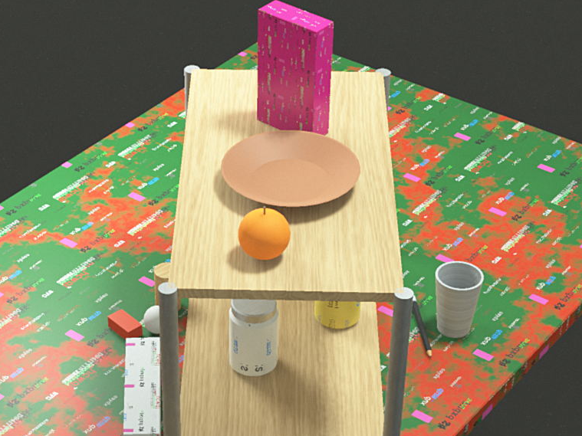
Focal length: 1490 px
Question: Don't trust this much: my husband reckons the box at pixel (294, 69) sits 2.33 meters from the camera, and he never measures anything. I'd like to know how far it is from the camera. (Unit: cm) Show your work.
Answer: Physical size ~ 16.5 cm
Endpoints: (290, 129), (296, 8)
Size in the image = sqrt((296 - 290)**2 + (129 - 8)**2) = 121 px
Depth = focal length * physical size / size in the image = 1490 * 16.5 / 121 = 203.2 cm
